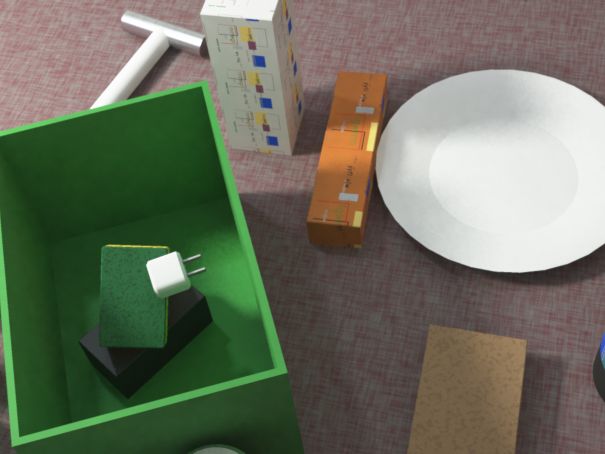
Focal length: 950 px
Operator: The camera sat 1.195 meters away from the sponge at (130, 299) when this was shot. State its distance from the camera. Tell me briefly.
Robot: According to the information above, 1.195 meters.
